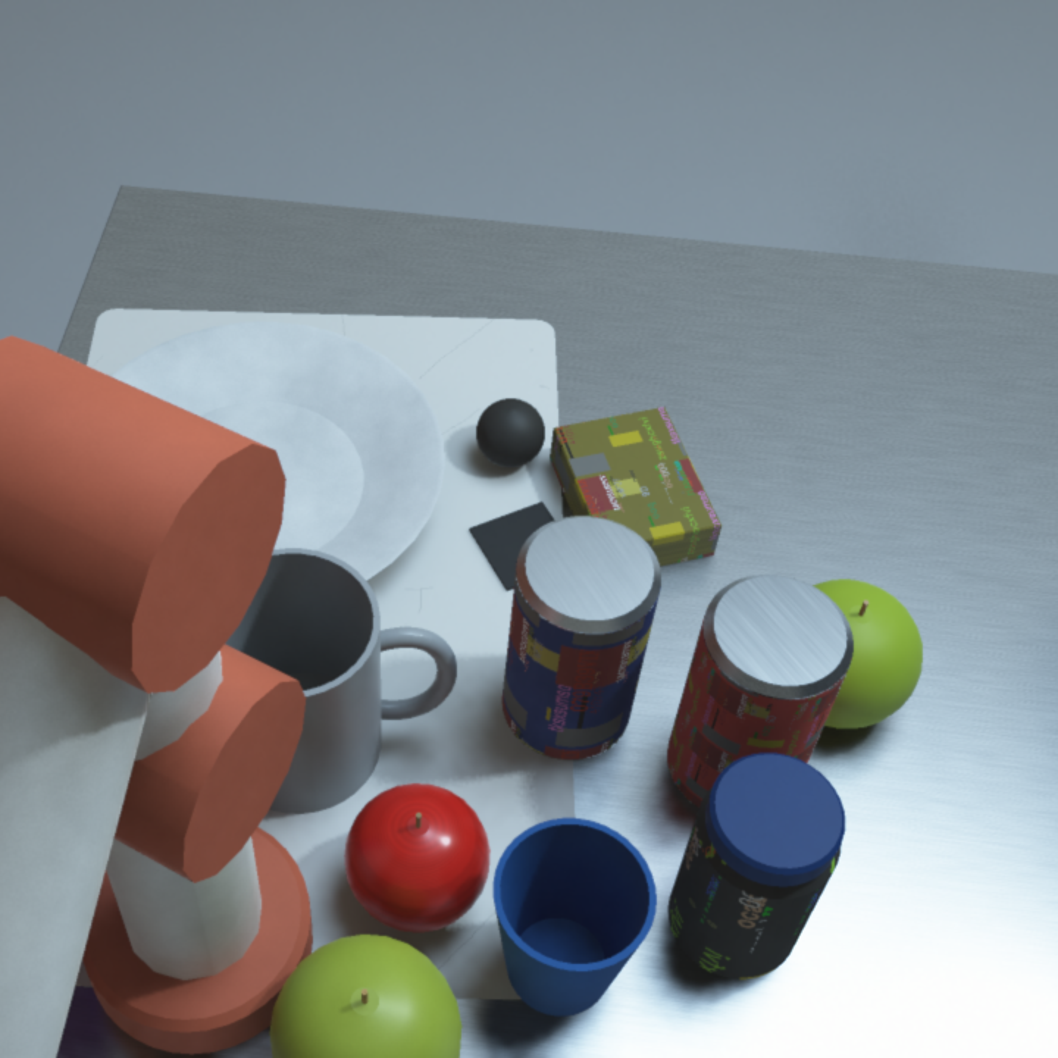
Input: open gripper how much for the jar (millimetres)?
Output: 58 millimetres wide.
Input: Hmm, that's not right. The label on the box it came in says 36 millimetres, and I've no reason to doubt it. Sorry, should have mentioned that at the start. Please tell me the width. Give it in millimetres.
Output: From what you told me, 36 millimetres.
